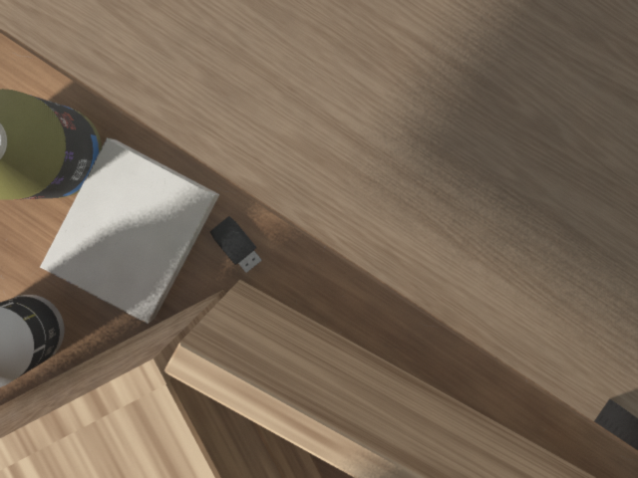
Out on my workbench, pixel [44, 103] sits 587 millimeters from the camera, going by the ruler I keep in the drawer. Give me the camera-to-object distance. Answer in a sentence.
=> Pixel [44, 103] sits 587 millimeters from the camera.
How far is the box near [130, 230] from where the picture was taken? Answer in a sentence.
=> The range from the camera to the box near [130, 230] is 658 millimeters.
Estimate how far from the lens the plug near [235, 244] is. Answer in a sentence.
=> The camera sees the plug near [235, 244] at a depth of 680 millimeters.
